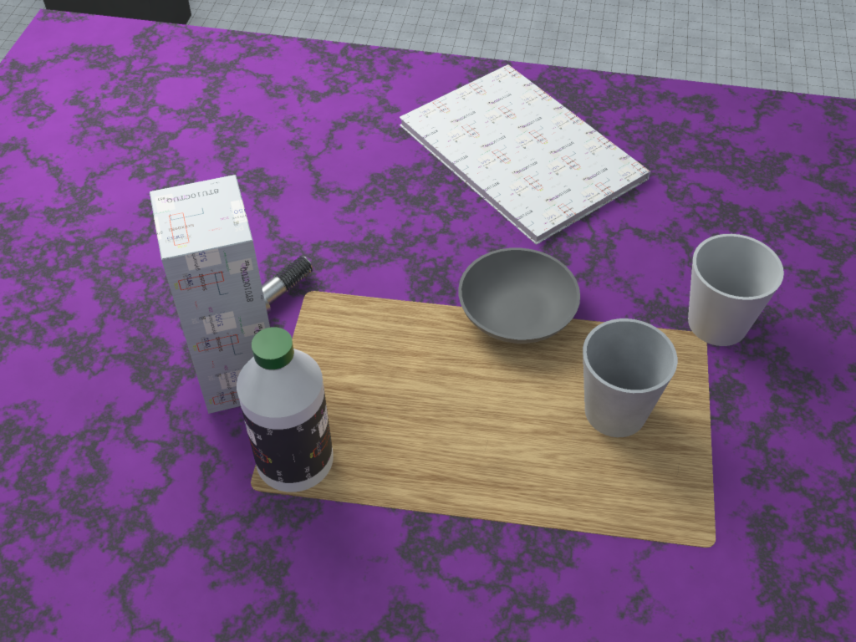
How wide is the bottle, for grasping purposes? Roughly 2.5 in
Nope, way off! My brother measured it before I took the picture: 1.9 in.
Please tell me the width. 1.9 in
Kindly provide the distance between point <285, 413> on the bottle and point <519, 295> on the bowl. Roughly 9.2 in
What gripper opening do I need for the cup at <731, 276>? Roughly 2.3 in
